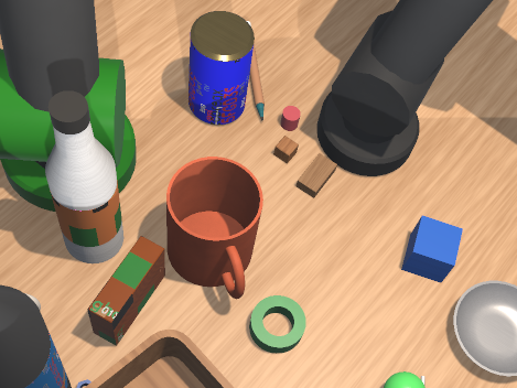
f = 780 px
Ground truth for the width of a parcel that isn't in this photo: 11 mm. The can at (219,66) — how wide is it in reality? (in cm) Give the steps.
Distance ≈ 81.9 cm
Edge pixels: (189, 65), (250, 71)
Span in the image = √((250 - 189)² + (71 - 65)²) = 61 px
True span = distance · span in the image / focal length = 81.9 · 61 / 780 = 6.4 cm
